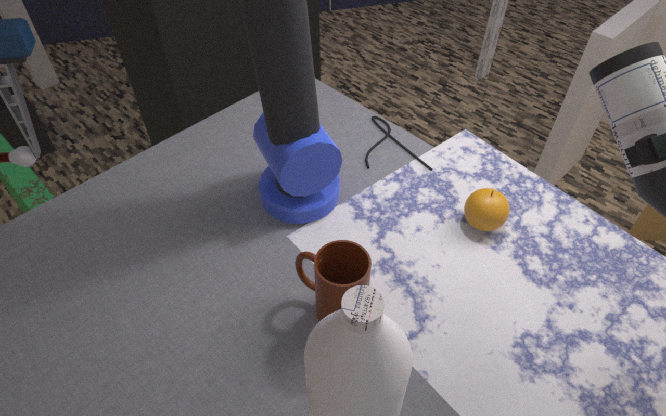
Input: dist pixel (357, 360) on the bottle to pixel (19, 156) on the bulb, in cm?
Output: roughly 46.1cm
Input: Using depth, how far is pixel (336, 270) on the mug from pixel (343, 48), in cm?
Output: It comes to 252cm.
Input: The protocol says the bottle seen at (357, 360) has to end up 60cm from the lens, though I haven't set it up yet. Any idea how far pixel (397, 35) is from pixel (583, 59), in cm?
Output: I get 156.8cm.
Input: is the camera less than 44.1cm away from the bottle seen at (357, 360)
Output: Yes
